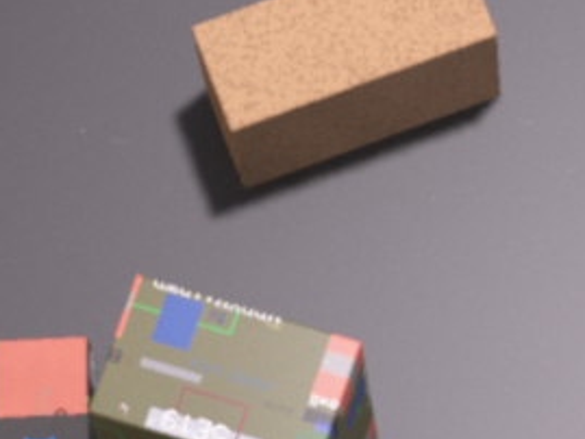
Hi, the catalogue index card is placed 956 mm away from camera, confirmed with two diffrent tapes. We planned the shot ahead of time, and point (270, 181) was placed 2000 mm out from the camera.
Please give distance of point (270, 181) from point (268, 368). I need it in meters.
0.21 m
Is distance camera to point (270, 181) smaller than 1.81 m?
no
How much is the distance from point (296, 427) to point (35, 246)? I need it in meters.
0.24 m
